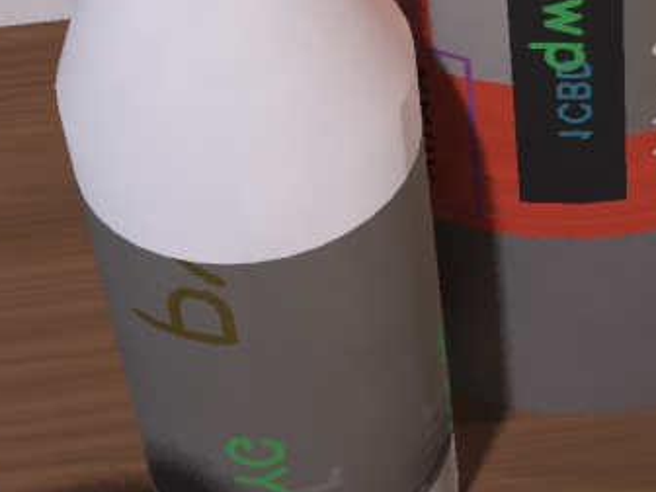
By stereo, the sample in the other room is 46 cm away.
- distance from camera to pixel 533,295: 36.1 cm
